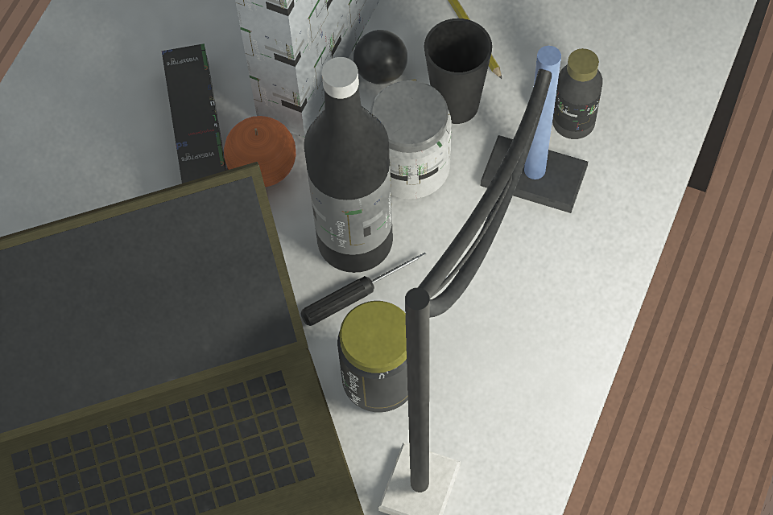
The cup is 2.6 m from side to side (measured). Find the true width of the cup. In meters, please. About 0.06 m, going by the photo. Is 2.6 m a typo?
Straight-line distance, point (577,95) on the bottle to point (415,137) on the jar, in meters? approximately 0.17 m
